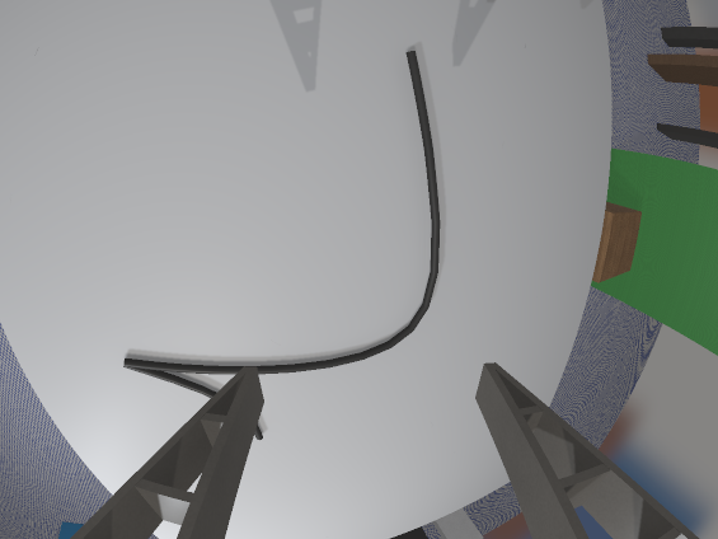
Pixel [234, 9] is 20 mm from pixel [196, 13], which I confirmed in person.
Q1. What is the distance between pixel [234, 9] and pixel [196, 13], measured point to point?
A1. 20 mm.

